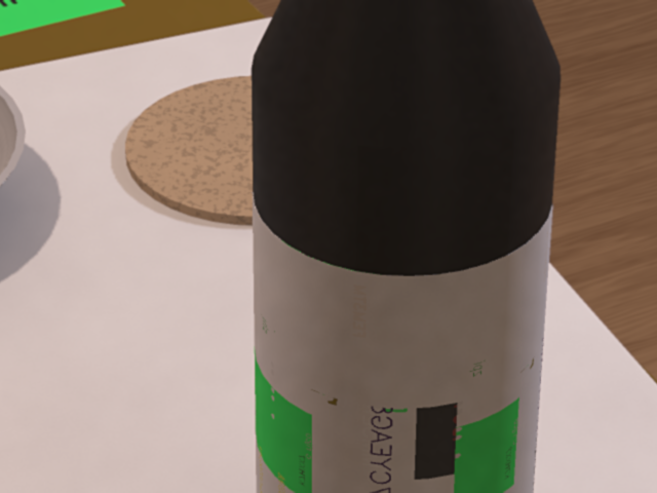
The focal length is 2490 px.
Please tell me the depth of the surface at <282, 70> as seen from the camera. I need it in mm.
About 592 millimetres.
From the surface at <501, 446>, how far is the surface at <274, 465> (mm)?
About 61 millimetres.
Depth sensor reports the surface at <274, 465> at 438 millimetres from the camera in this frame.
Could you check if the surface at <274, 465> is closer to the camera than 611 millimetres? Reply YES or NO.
YES.
